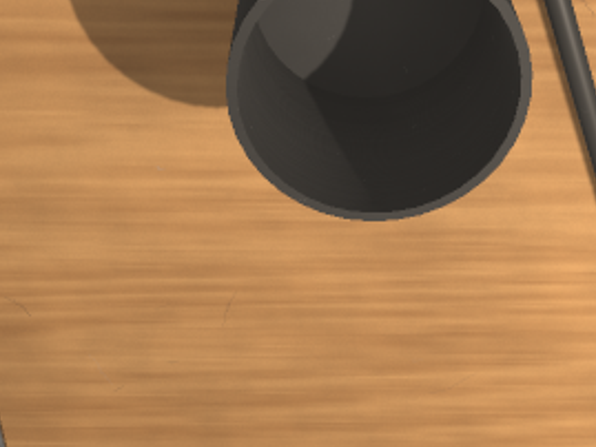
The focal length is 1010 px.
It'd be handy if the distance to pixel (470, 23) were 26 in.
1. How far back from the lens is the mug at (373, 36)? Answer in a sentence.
In camera coordinates, the mug at (373, 36) has a depth of 13 in.
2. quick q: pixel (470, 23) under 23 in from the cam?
yes
